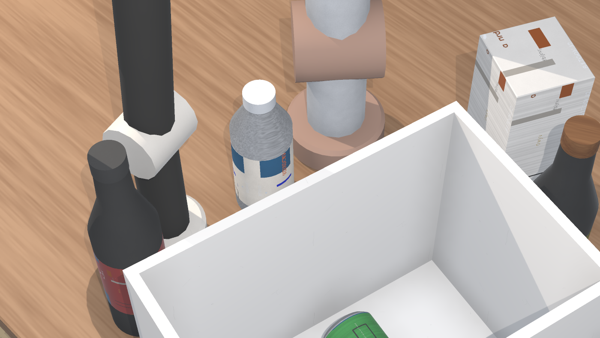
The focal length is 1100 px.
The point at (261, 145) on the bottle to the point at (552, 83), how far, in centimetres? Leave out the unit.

26.4

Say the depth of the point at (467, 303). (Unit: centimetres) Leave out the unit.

102.7

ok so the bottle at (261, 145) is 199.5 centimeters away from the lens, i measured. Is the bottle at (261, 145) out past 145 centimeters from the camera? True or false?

True.

